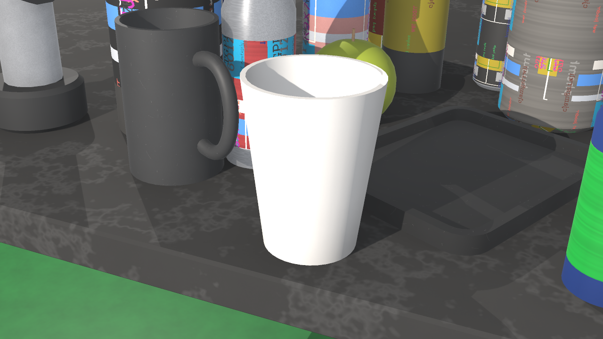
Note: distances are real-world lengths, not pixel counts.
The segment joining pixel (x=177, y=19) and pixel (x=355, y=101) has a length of 20.2cm.
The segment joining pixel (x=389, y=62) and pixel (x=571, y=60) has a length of 14.2cm.
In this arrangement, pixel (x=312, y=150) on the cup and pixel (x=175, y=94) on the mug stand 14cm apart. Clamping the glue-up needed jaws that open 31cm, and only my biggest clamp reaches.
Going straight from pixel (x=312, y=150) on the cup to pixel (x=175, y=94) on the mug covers 14cm.
